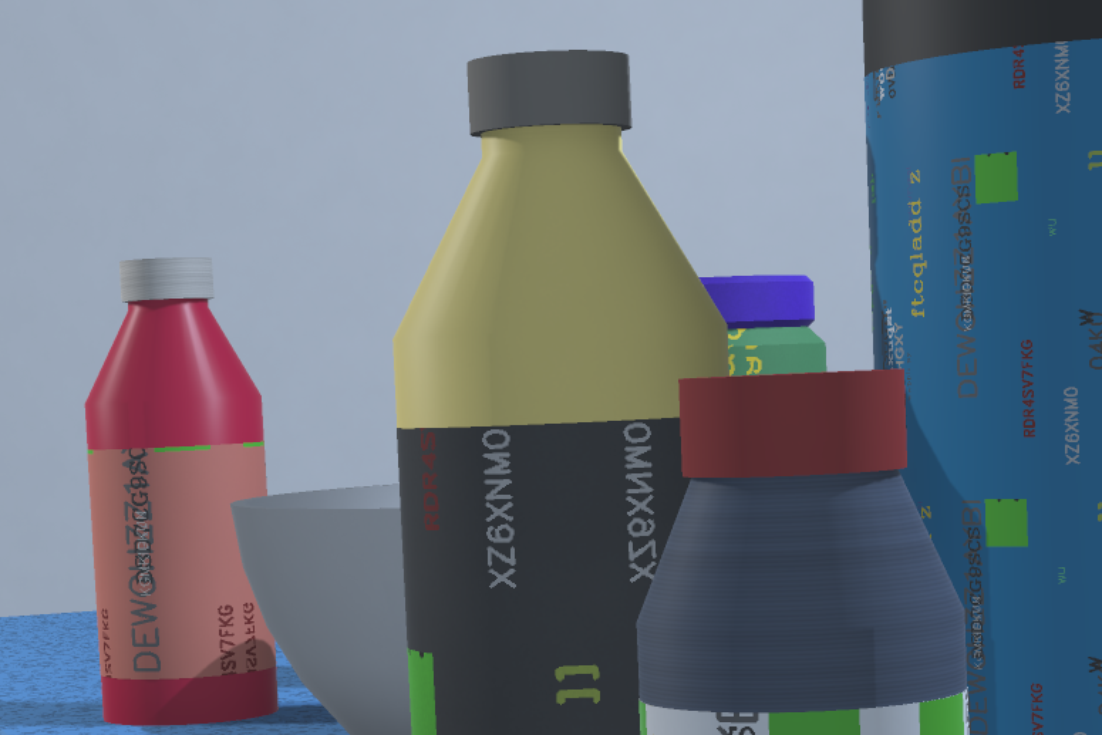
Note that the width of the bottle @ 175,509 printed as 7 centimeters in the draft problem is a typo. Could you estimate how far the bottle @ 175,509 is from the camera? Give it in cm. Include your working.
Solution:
Real size ≈ 5.7 cm
Edges: (89, 496), (265, 485)
Size in pixels = sqrt((265 - 89)^2 + (496 - 485)^2) = 176 px
Focal length ≈ 2840 px
Distance from the camera = focal length * real size / size in pixels = 2840 * 5.7 / 176 = 92.0 cm
